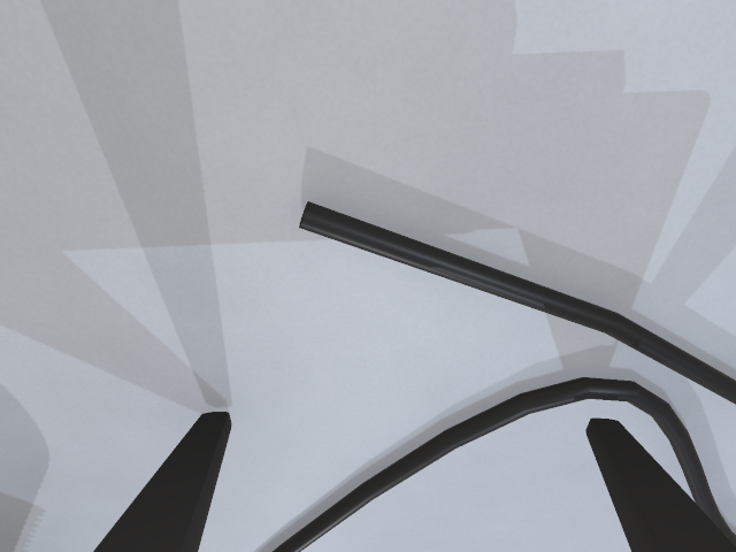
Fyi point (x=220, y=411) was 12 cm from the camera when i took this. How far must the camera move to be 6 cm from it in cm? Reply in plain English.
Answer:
That would be 6 cm.
